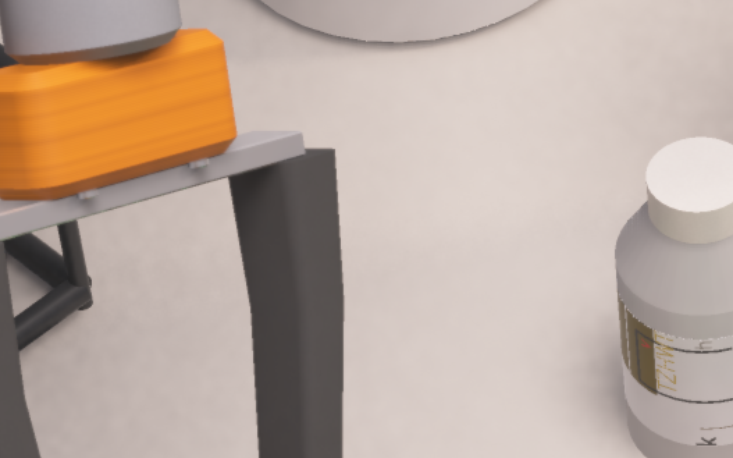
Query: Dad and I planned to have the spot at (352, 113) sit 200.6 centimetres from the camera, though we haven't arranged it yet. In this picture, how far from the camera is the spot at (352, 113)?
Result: 149.7 centimetres.
